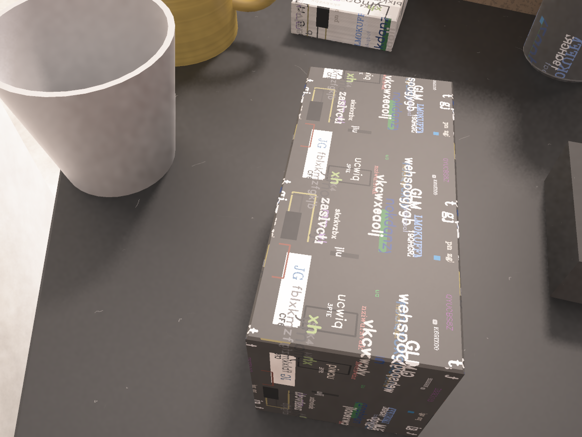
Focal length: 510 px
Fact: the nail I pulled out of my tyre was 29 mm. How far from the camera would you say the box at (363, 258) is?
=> 165 mm
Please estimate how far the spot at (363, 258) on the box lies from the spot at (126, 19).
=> 180 mm
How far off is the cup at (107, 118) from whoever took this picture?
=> 215 mm
